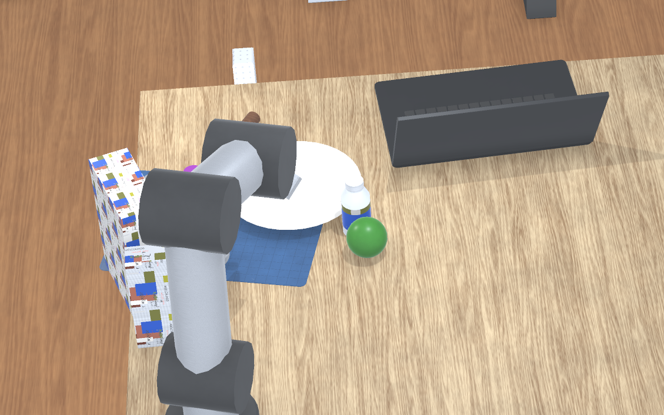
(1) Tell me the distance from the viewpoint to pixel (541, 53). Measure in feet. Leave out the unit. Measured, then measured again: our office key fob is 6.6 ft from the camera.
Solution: 17.7
